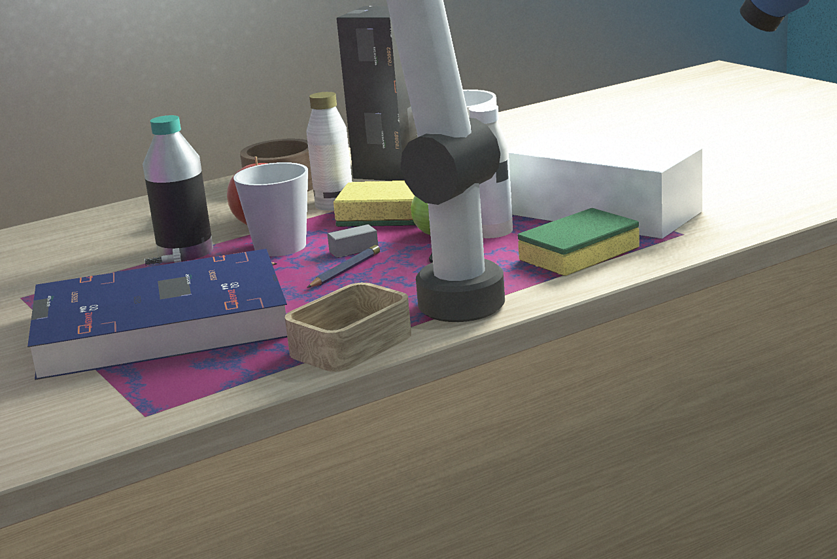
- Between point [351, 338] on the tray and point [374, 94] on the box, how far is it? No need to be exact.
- 21 in
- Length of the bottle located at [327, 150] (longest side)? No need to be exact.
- 5 in
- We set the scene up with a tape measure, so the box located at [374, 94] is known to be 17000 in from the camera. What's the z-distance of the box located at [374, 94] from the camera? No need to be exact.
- That 17000 in doesn't fit this picture. I'd estimate 60 in.
